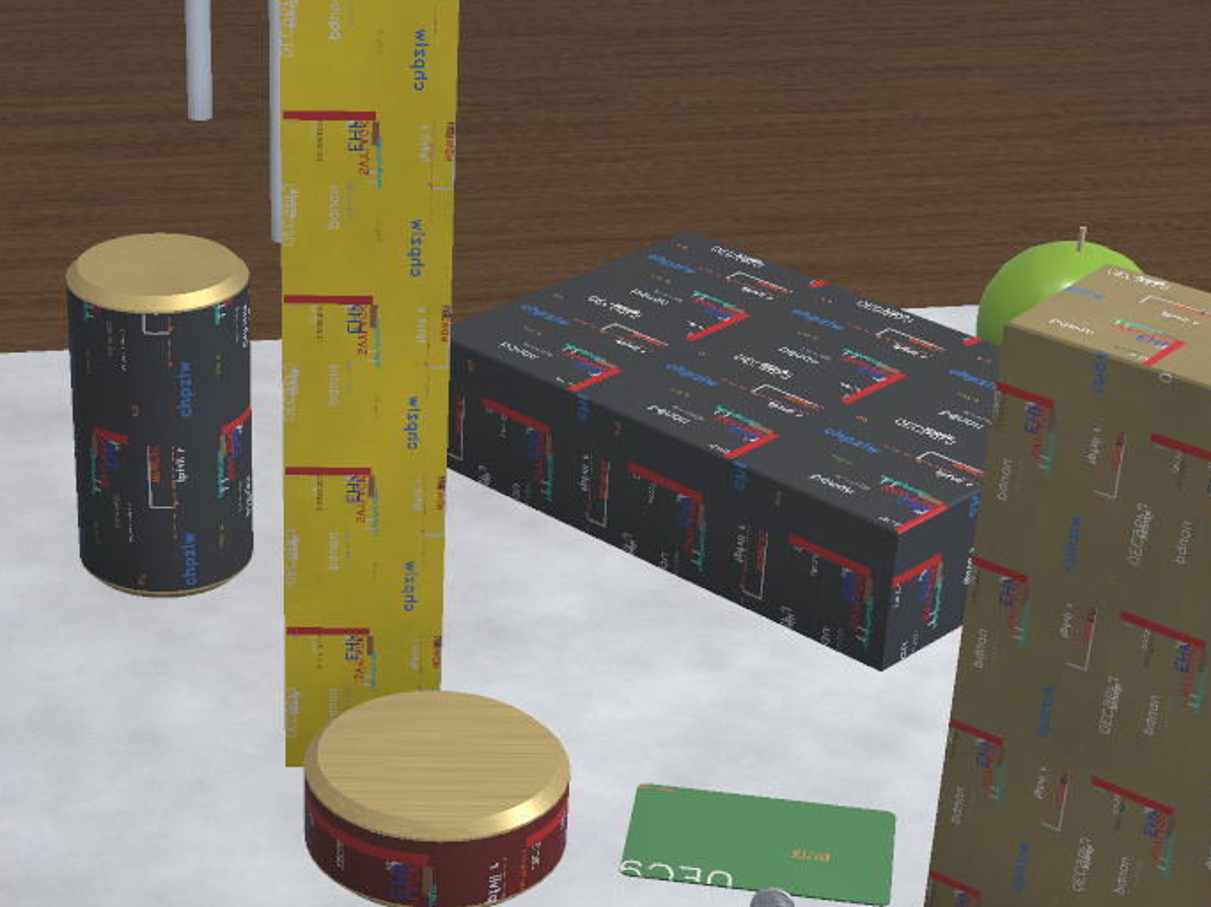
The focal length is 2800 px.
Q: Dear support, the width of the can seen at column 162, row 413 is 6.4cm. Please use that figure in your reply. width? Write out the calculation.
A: Real size ≈ 6.4 cm, as given
So the width is 6.4 cm.
